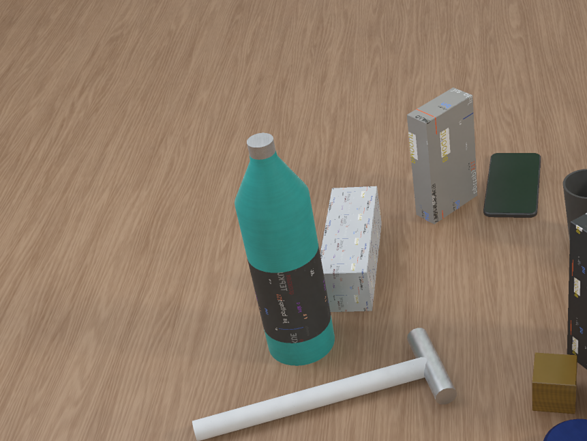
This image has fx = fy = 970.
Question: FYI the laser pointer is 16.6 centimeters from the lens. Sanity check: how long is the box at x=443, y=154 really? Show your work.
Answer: Distance from the camera ≈ 140.2 cm
Endpoints: (439, 95), (445, 216)
Size in the image = √((445 − 439)² + (216 − 95)²) = 121 px
Physical size = distance from the camera × size in the image / focal length = 140.2 × 121 / 970 = 17.5 cm
